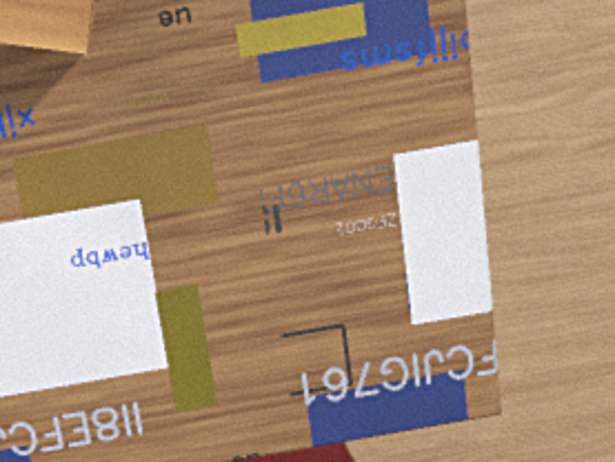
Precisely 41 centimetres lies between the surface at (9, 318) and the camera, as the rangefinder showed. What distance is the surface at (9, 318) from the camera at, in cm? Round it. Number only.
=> 41
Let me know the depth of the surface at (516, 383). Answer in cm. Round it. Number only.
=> 141
